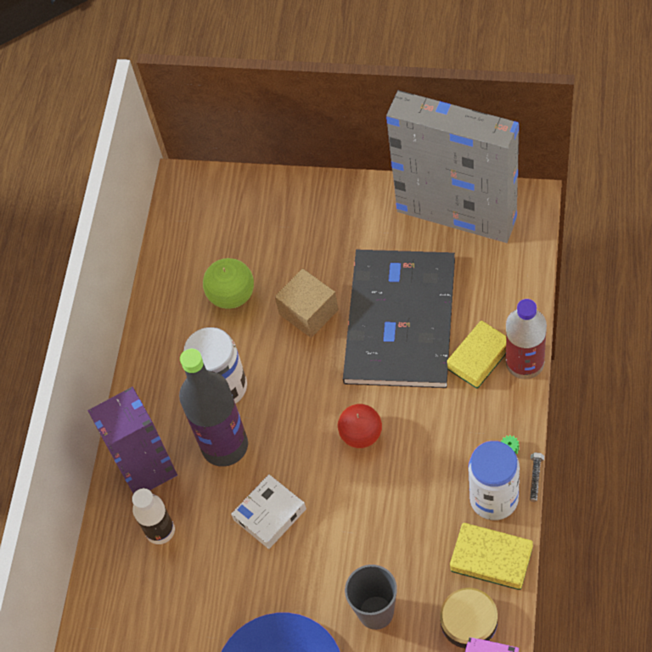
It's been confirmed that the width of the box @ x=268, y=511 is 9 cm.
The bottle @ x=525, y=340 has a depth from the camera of 237 cm.
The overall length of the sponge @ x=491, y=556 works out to 11 cm.
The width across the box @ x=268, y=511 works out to 9 cm.
